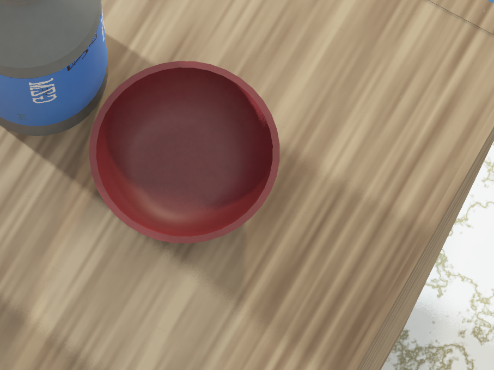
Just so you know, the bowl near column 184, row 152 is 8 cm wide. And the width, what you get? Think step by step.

Actual size = 8.0 cm (given)
Answer: 8.0 cm
